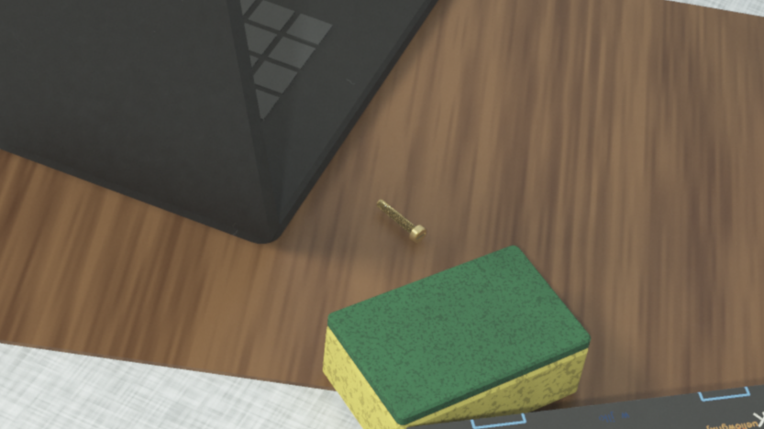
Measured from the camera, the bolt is 28.6 inches away.
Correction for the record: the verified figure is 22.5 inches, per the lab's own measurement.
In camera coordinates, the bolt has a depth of 22.5 inches.
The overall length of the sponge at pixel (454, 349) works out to 2.9 inches.
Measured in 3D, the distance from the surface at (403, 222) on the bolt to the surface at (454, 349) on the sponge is 3.1 inches.
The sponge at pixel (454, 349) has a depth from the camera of 20 inches.
